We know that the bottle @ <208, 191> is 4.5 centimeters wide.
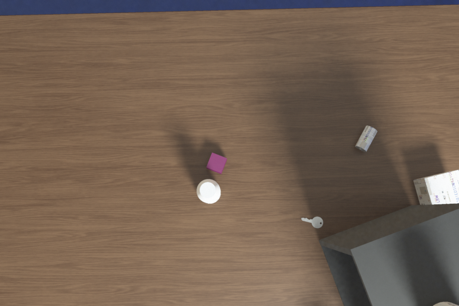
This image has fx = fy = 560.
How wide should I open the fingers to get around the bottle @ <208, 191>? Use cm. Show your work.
Actual size ≈ 4.5 cm (given)
So the width is 4.5 cm.
